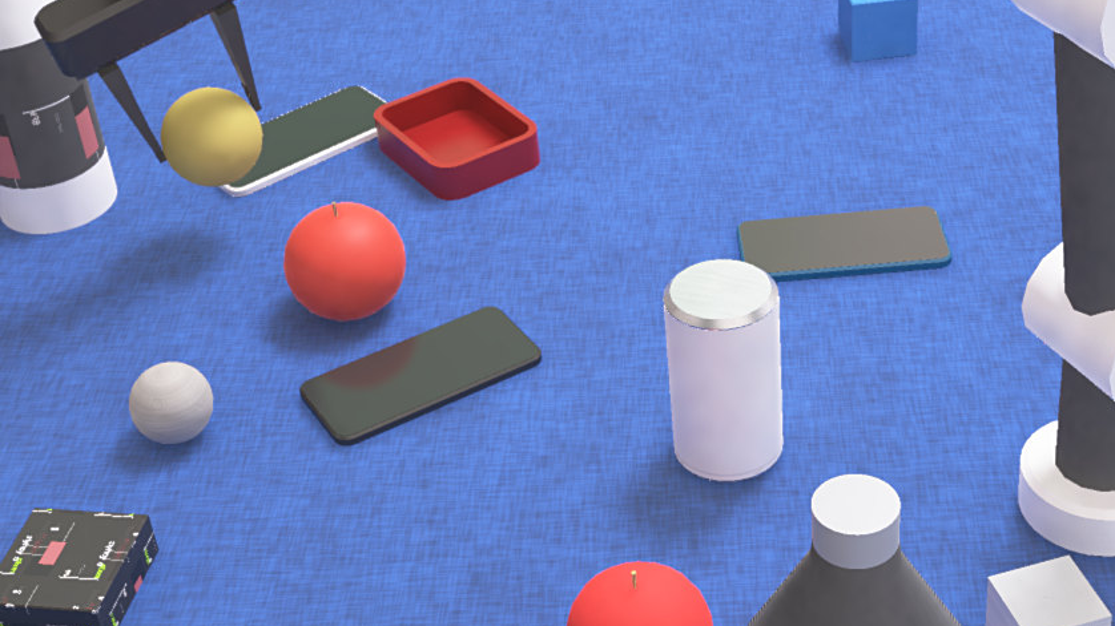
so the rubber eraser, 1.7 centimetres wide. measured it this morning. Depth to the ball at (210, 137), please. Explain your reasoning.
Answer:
Real span ≈ 6.9 cm
Edge pixels: (175, 102), (247, 173)
Span in the image = √((247 - 175)² + (173 - 102)²) = 101 px
Focal length ≈ 1840 px
Distance from the camera = focal length × real span / span in the image = 1840 × 6.9 / 101 = 125.7 cm
